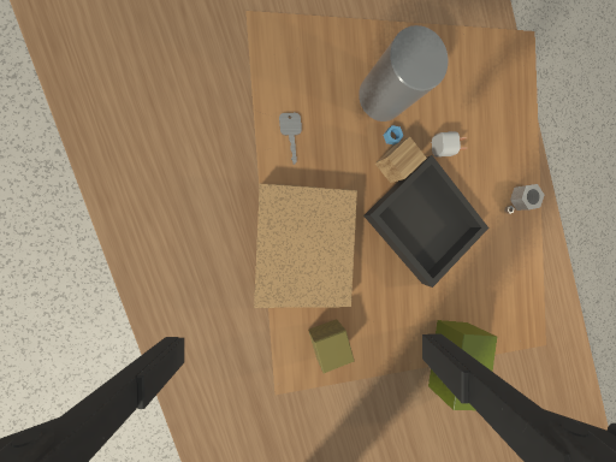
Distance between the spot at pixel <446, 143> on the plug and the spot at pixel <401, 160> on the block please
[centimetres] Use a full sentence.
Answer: The vector from the spot at pixel <446, 143> on the plug to the spot at pixel <401, 160> on the block has a length of 7.1 centimeters.
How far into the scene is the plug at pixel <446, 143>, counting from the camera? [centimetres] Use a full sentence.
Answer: The distance between the lens and the plug at pixel <446, 143> is 32.8 centimeters.
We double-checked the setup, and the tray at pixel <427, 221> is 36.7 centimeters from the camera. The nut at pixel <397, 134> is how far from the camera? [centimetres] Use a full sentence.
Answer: The nut at pixel <397, 134> sits 35.4 centimeters from the camera.
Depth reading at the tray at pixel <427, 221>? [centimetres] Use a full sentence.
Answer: Seen from the camera, the tray at pixel <427, 221> lies at a depth of 36.7 centimeters.
